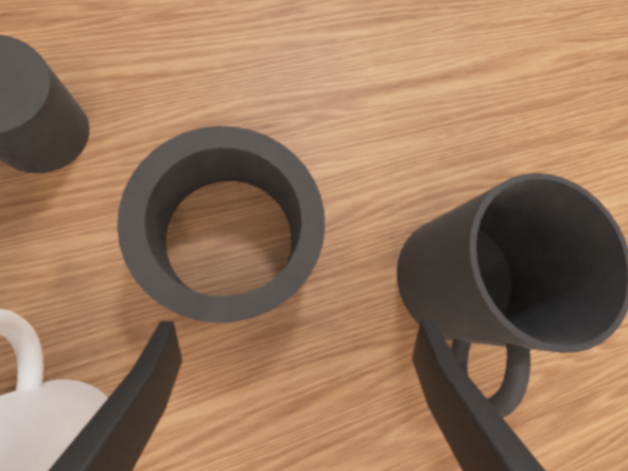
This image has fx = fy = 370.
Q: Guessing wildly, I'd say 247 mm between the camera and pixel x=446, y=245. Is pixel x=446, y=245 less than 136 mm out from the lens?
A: no
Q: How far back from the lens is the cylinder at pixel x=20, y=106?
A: The distance between the lens and the cylinder at pixel x=20, y=106 is 176 mm.
